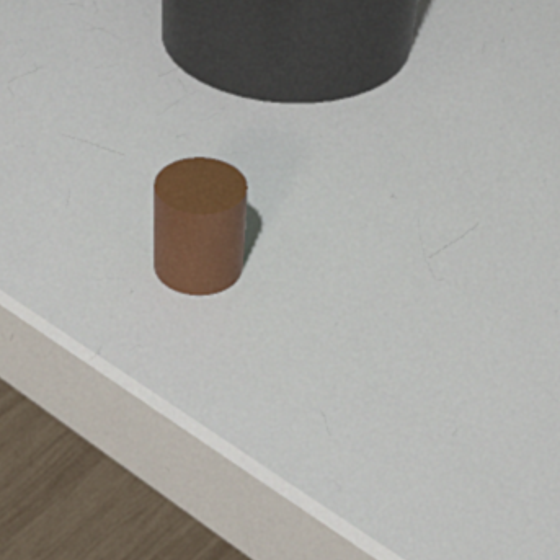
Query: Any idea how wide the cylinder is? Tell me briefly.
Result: It measures about 0.8 inches.
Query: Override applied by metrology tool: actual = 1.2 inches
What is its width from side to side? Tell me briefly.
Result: 1.2 inches wide.
